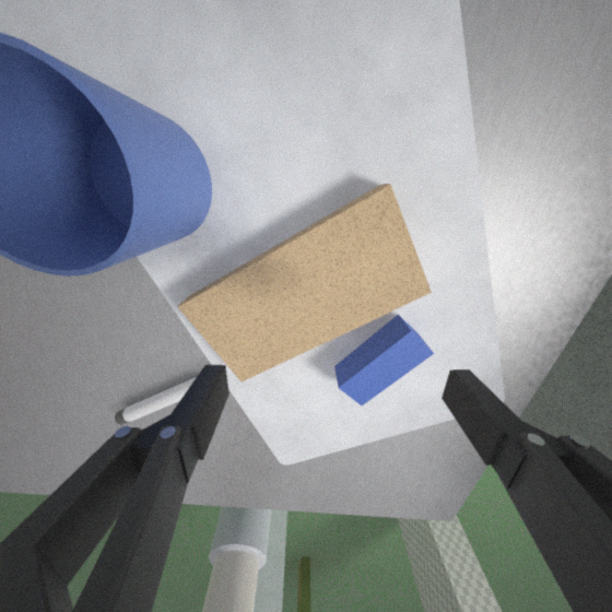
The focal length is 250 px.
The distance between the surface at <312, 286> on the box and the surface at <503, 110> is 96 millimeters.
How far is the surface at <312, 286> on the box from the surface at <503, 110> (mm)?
No need to estimate: it's 96 millimetres.
